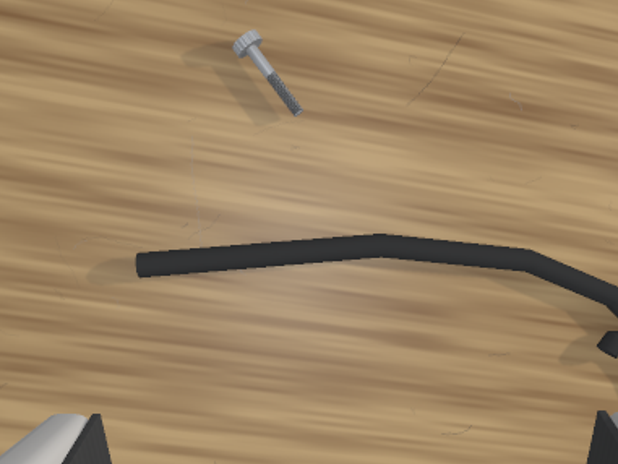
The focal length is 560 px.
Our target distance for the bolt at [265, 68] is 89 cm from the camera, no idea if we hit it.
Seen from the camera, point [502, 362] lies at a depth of 14.4 cm.
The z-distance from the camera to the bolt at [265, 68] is 13.6 cm.
